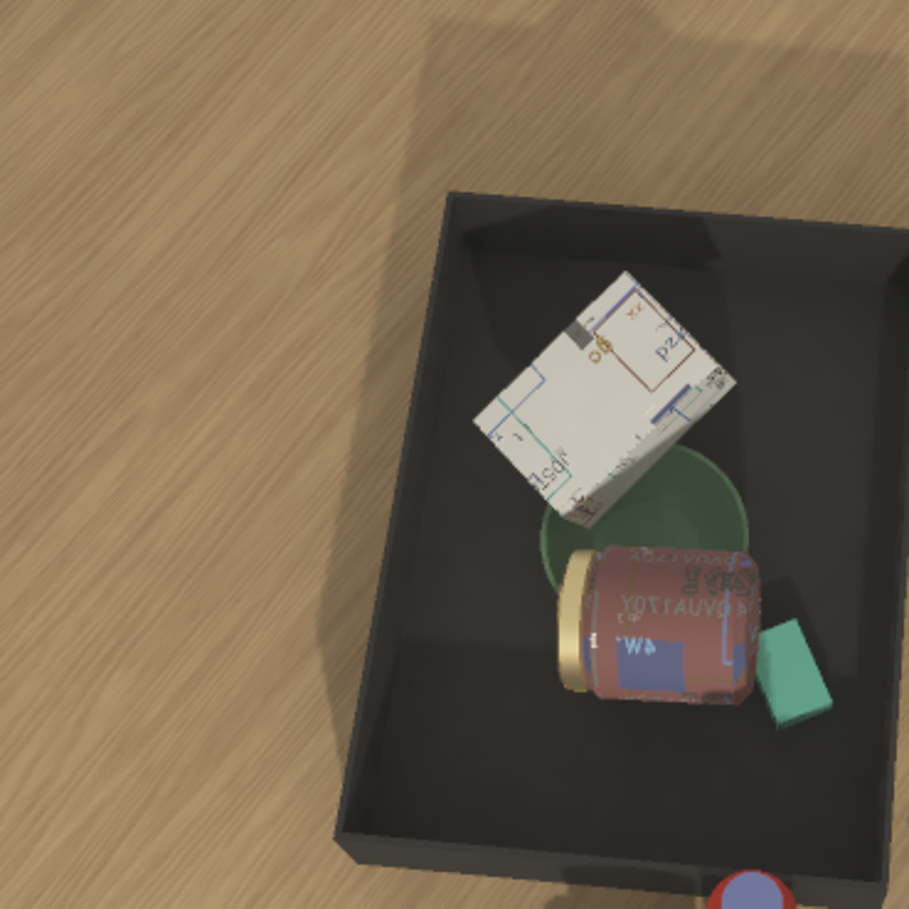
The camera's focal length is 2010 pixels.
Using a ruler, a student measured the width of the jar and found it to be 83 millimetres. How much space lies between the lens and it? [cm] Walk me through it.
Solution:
Real size ≈ 8.3 cm (as stated)
Edges: (557, 620), (756, 629)
Size in pixels = sqrt((756 - 557)^2 + (629 - 620)^2) = 199 px
Depth = focal length * real size / size in pixels = 2010 * 8.3 / 199 = 83.8 cm
